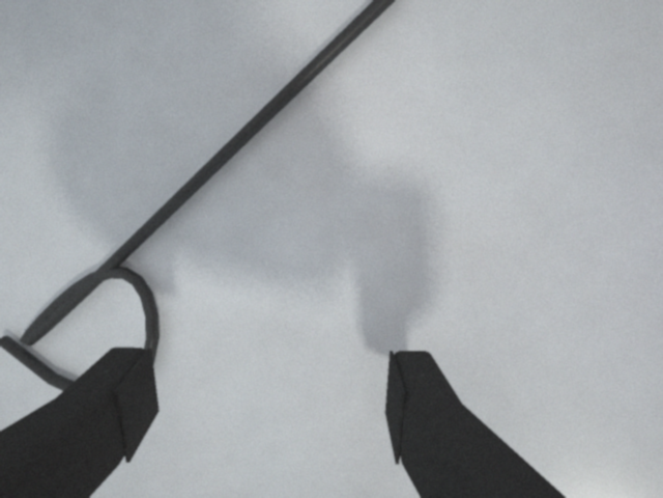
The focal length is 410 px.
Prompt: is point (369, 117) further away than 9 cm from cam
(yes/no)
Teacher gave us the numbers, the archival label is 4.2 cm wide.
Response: Yes

